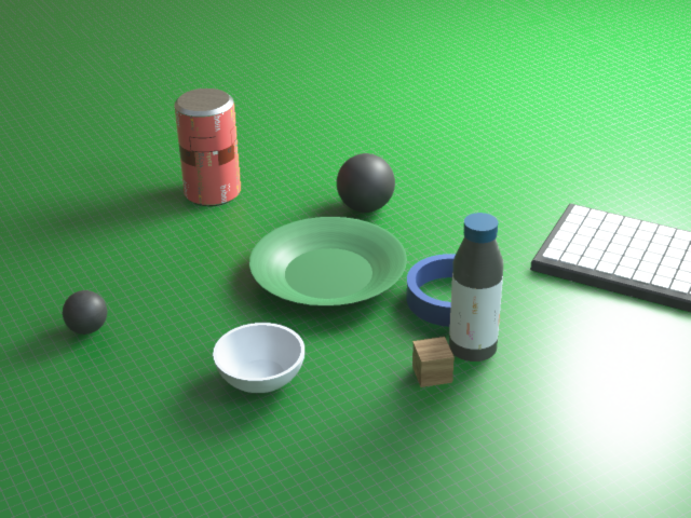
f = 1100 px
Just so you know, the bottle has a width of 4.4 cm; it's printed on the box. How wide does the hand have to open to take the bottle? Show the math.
Real span = 4.4 cm (as stated)
So the width is 4.4 cm.
